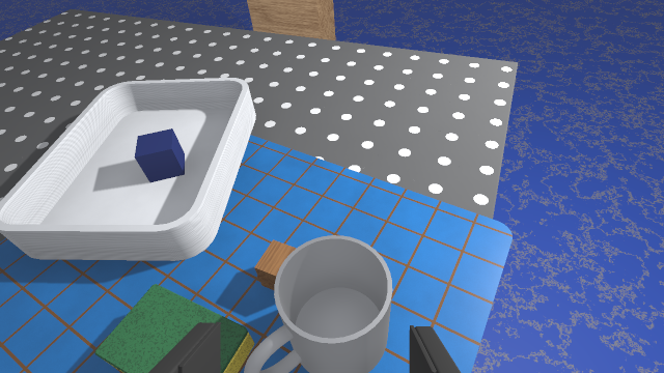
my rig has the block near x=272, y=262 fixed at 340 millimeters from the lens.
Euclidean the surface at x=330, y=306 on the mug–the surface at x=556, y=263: 1206 millimeters
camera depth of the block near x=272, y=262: 340 millimeters
